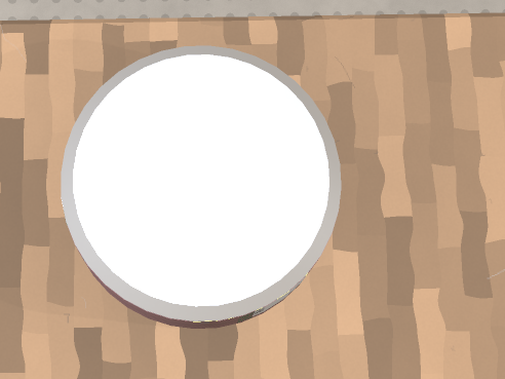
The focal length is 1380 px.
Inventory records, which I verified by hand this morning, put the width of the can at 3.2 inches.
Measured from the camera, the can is 15.9 inches away.
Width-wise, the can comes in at 3.2 inches.
